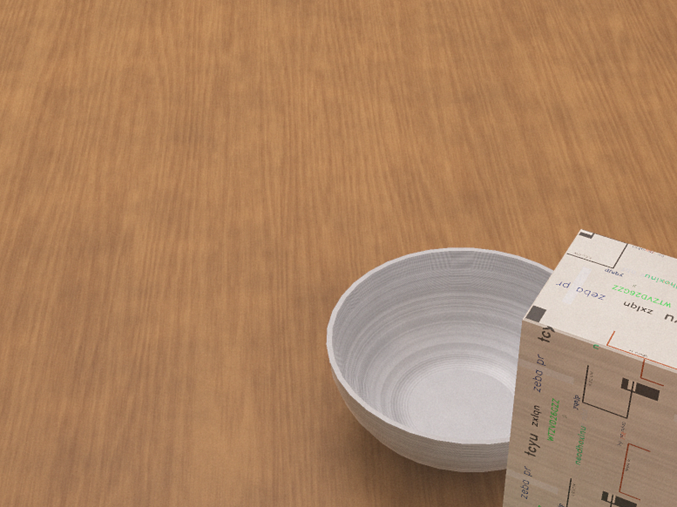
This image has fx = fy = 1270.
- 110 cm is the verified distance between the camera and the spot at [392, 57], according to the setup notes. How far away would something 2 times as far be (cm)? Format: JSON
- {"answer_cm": 220}
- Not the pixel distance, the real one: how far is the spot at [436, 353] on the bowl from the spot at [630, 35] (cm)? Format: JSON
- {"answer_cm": 46.3}
